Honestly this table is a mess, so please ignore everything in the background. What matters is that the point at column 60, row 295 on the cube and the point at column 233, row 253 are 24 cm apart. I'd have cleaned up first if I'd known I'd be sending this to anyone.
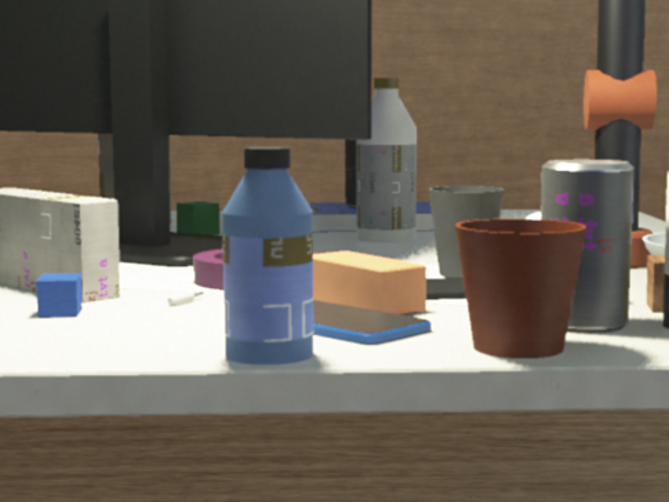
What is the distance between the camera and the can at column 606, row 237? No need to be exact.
It's 92 cm away.
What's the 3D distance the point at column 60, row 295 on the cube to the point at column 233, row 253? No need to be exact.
24 cm, as you mentioned.
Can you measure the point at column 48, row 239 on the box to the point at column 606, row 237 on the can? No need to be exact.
Straight line: 52 cm.
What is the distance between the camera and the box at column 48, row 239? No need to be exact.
The camera is 111 cm from the box at column 48, row 239.
